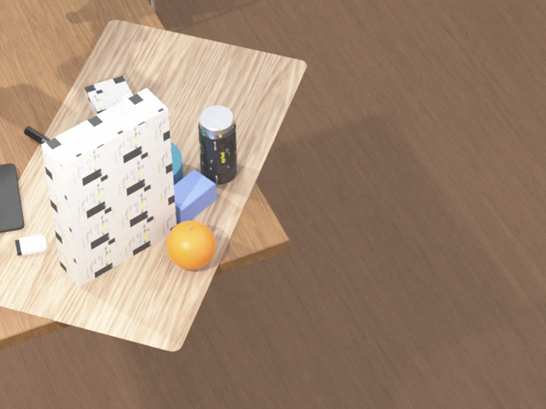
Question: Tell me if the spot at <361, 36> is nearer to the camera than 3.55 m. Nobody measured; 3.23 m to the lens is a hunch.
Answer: No.

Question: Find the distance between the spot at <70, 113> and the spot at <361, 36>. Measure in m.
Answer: 1.53

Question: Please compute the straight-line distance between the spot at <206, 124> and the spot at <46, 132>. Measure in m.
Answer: 0.34

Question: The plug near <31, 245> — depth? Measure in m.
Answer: 2.81

